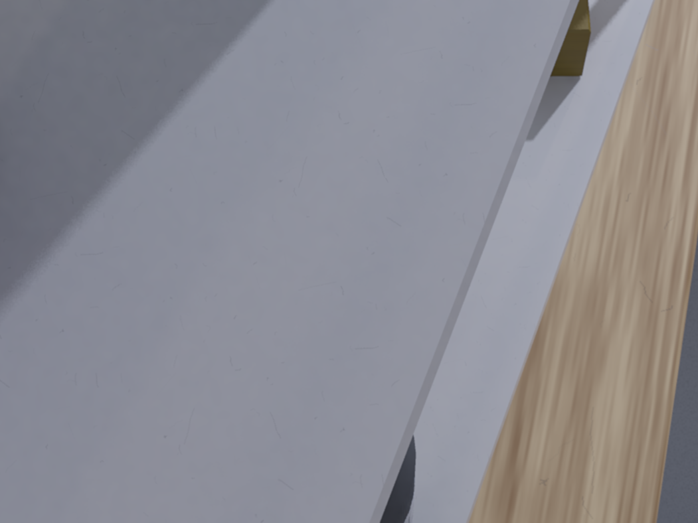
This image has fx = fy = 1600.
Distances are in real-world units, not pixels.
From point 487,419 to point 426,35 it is 12 inches.
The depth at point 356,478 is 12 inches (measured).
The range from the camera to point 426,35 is 14 inches.
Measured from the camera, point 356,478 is 12 inches away.
